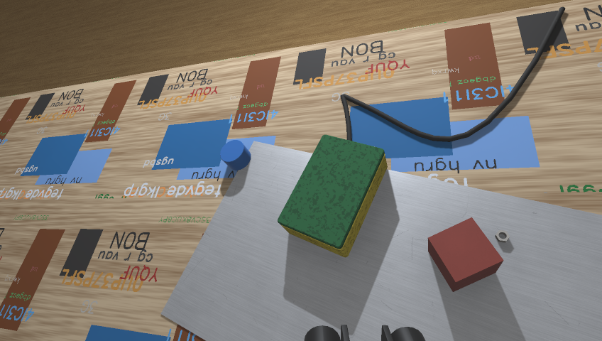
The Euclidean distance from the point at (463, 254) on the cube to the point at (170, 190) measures 369 mm.
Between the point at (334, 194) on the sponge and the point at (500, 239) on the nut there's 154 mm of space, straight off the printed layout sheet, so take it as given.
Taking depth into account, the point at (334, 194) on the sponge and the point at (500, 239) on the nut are 154 mm apart.
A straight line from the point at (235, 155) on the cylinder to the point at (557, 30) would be 410 mm long.
